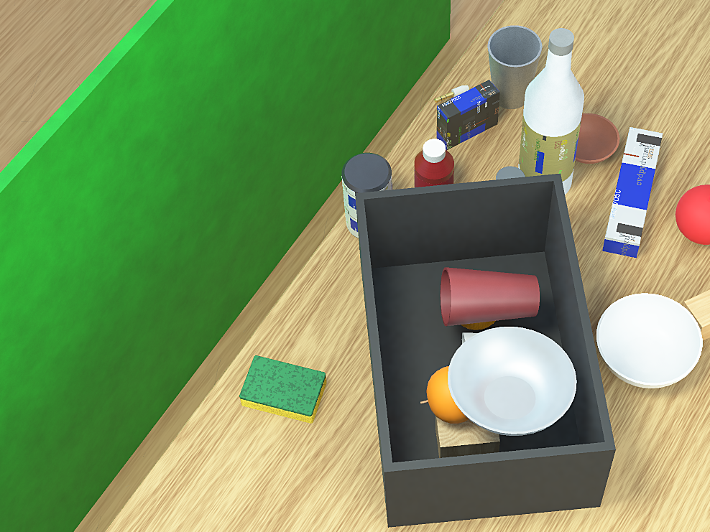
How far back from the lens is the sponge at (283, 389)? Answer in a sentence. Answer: Seen from the camera, the sponge at (283, 389) lies at a depth of 1.79 m.
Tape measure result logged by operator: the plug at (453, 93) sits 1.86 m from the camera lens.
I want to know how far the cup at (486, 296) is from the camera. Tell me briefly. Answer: The cup at (486, 296) sits 1.57 m from the camera.
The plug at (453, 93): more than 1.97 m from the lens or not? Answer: no
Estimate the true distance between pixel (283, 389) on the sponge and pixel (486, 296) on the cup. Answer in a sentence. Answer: The 3D distance between pixel (283, 389) on the sponge and pixel (486, 296) on the cup comes to 0.26 m.
